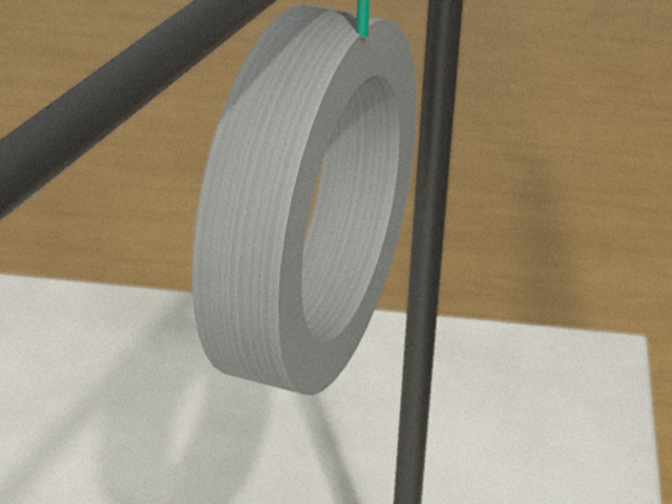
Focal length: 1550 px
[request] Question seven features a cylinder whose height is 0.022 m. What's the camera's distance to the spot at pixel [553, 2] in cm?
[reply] 351.8 cm
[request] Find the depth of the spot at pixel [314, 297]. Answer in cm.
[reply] 46.3 cm
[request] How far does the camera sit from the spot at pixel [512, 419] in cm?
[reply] 72.9 cm
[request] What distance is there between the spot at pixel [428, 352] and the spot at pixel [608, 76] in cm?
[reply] 272.8 cm
